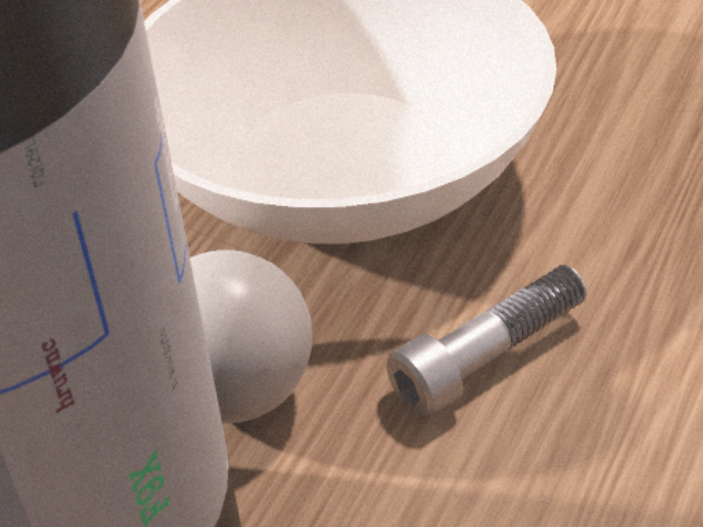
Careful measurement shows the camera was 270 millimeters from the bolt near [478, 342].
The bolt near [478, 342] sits 270 millimeters from the camera.
